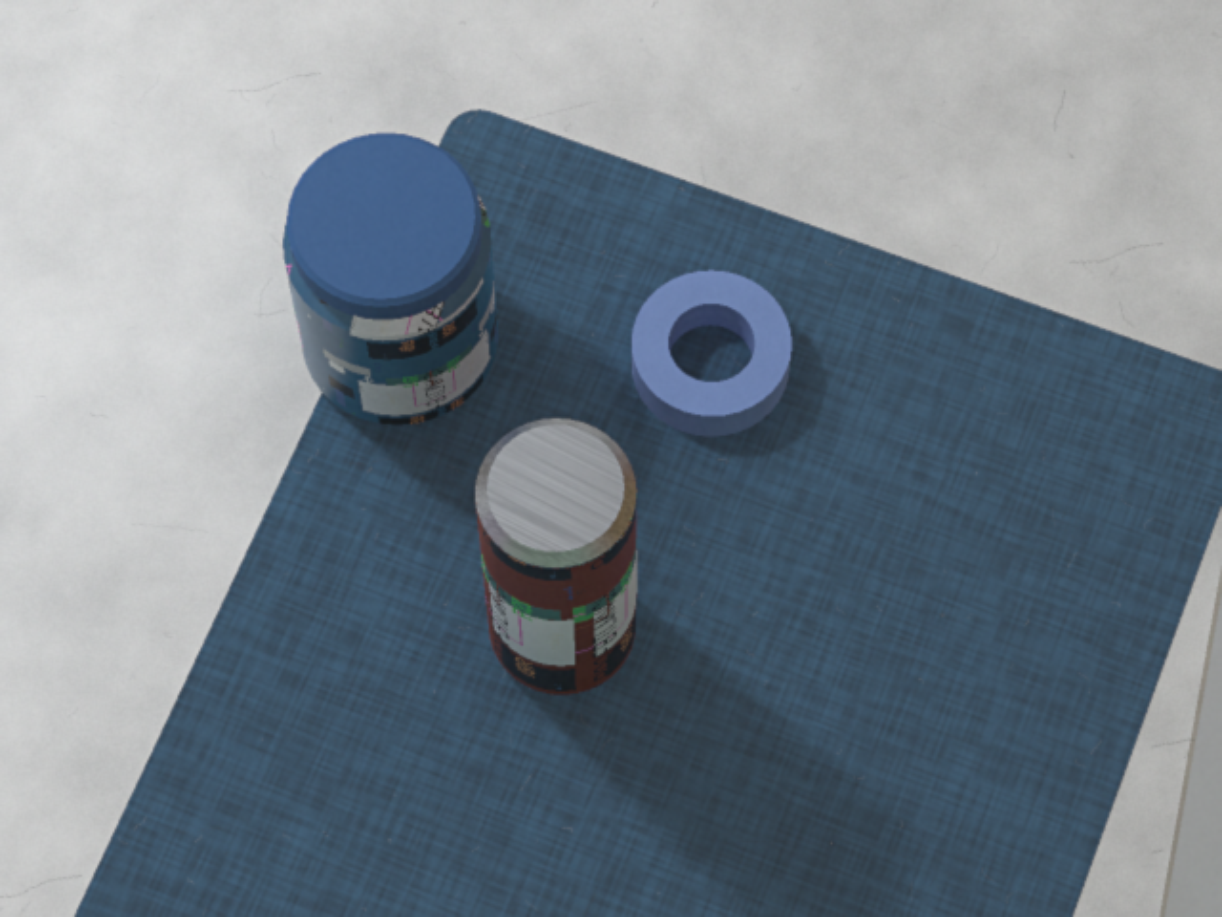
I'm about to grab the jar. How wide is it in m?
roughly 0.072 m
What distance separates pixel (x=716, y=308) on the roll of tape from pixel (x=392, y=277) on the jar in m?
I'd say 0.148 m.
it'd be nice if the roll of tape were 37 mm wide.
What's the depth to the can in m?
1.176 m.
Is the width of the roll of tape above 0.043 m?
yes
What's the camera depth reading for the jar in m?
The depth is 1.248 m.
